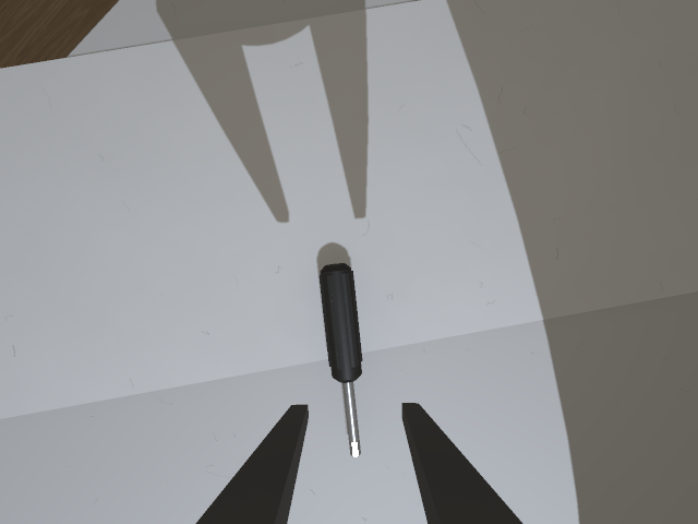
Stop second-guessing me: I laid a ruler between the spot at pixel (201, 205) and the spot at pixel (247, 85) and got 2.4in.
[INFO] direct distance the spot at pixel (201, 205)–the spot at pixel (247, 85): 2.4in
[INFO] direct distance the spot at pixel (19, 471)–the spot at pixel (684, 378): 13.7in
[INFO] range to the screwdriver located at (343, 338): 6.8in
